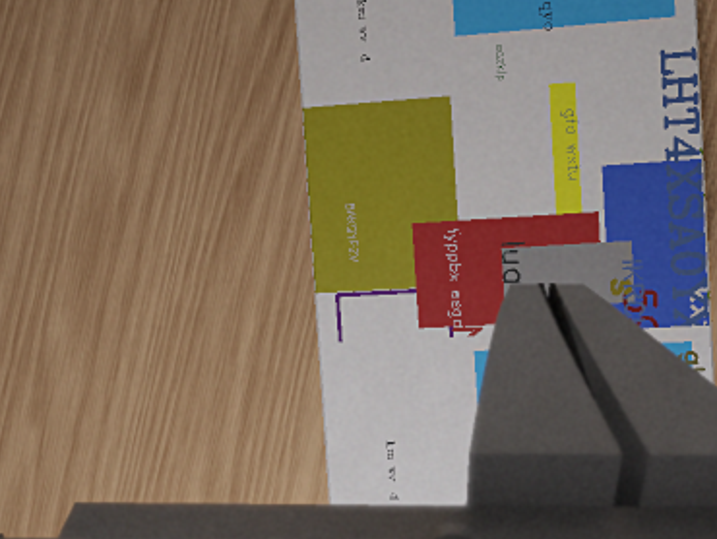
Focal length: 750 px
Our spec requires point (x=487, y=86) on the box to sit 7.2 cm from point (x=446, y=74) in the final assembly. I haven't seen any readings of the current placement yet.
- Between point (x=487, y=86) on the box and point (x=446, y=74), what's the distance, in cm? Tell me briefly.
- Roughly 1.1 cm.
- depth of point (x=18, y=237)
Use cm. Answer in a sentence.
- Point (x=18, y=237) sits about 27.1 cm away.
